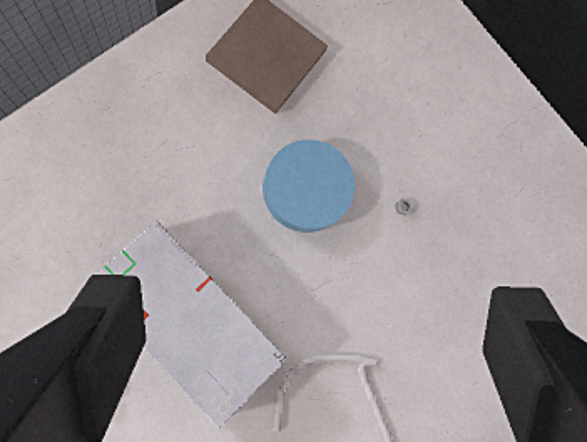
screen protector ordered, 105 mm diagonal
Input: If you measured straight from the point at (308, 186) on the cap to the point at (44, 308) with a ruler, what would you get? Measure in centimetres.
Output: Approximately 17.2 cm
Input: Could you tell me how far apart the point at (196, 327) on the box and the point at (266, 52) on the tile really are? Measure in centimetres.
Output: Approximately 18.2 cm
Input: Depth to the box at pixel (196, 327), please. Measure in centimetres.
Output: Approximately 33.7 cm
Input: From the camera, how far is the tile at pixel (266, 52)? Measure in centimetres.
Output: Approximately 39.6 cm
